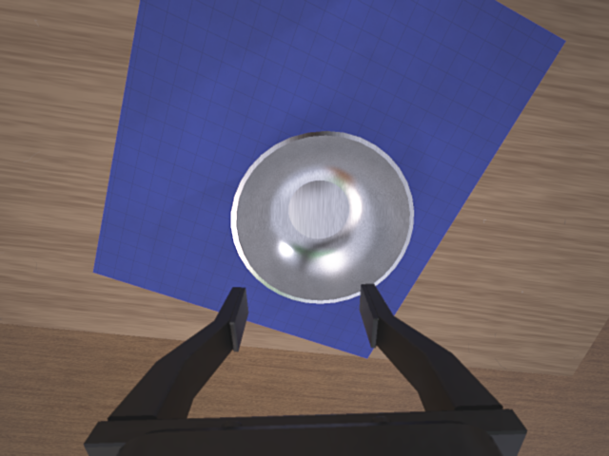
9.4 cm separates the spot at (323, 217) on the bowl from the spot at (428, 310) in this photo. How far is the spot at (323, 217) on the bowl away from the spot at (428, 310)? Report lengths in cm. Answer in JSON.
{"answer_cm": 9.4}
